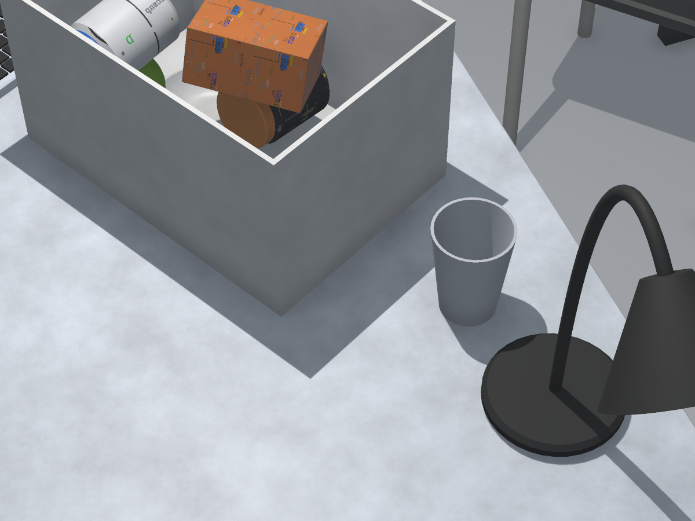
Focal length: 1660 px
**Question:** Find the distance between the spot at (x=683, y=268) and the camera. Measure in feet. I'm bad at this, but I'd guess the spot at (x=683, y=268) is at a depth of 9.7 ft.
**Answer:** 9.5 ft

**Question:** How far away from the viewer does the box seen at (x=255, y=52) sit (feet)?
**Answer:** 5.4 ft

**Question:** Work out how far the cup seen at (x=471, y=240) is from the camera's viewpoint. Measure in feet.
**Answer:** 5.4 ft

